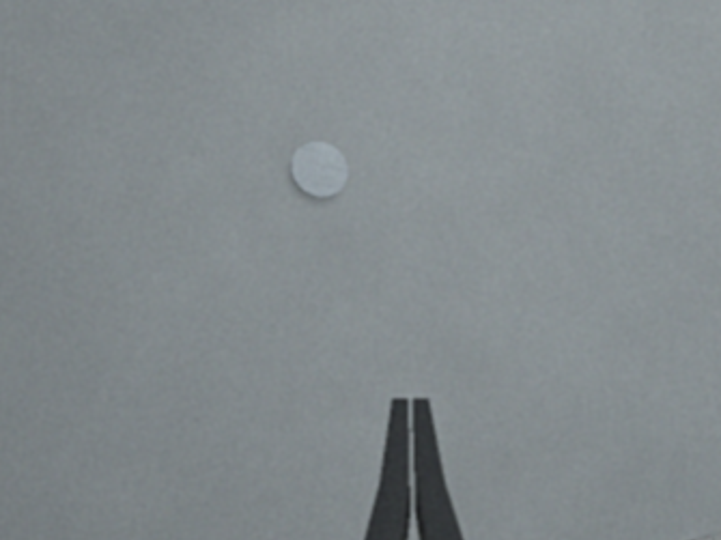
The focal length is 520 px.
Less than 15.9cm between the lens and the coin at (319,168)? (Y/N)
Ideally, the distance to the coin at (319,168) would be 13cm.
N
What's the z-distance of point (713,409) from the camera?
Roughly 26.1cm.
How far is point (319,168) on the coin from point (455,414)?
About 12.1cm.
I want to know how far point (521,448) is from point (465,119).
That's roughly 15.7cm.
